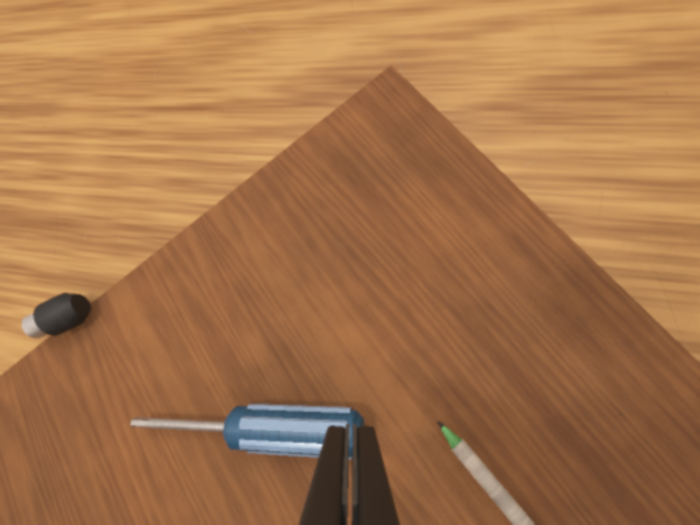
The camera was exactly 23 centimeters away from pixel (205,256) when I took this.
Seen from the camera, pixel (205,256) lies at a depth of 23 centimeters.
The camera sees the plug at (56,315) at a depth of 22 centimeters.
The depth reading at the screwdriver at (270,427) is 18 centimeters.
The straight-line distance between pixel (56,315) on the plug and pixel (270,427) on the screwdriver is 14 centimeters.
